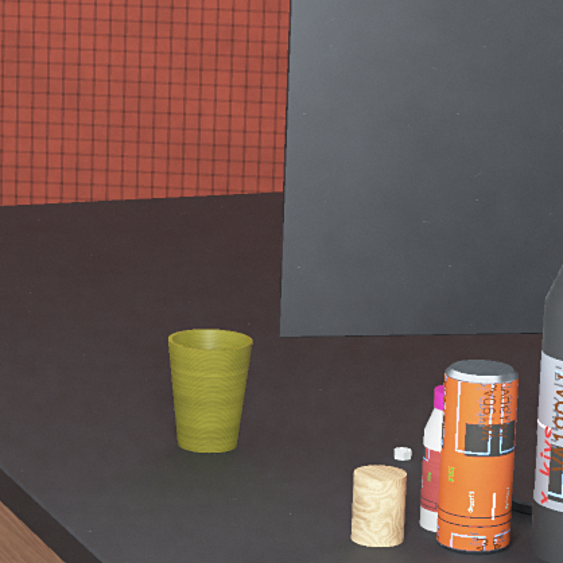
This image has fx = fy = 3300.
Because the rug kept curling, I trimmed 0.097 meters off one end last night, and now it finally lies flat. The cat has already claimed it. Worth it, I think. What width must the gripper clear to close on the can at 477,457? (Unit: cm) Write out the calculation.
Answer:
Depth ~ 236.5 cm
Edges: (440, 455), (514, 459)
Size in pixels = sqrt((514 - 440)**2 + (459 - 455)**2) = 74 px
Real size = depth * size in pixels / focal length = 236.5 * 74 / 3300 = 5.3 cm
